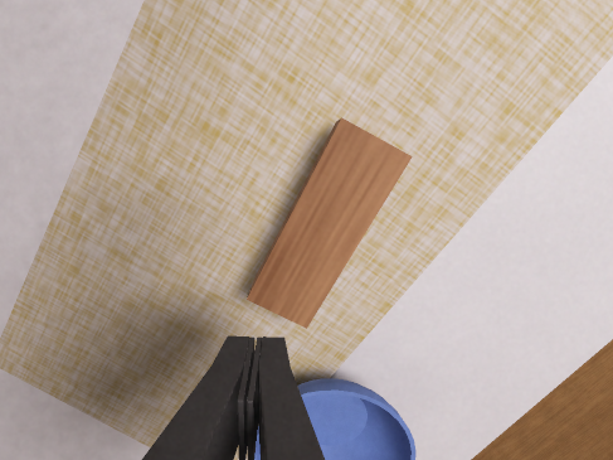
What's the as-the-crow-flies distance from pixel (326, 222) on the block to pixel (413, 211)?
Approx. 2.6 inches.

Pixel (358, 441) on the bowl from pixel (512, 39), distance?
Approx. 11.3 inches.

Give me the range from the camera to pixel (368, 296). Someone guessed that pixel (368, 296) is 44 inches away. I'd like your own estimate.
Approx. 8.9 inches.

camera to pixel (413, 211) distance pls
Approx. 8.3 inches.

